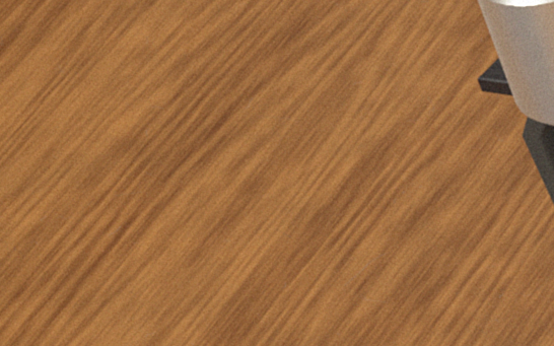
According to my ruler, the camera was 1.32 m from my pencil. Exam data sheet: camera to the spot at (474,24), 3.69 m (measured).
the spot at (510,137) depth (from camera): 3.56 m
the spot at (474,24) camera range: 3.69 m
